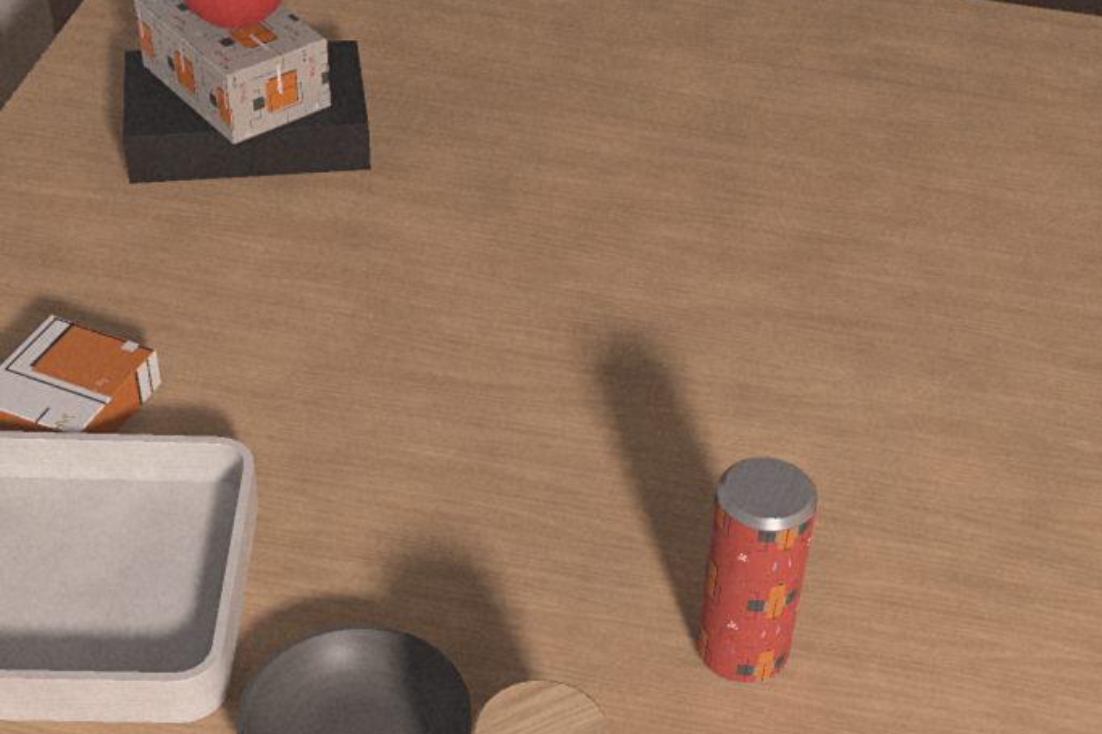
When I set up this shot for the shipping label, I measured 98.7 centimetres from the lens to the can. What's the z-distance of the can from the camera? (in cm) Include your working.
Depth ≈ 98.7 cm (your figure)
No estimate is needed, so the answer is 98.7 cm.
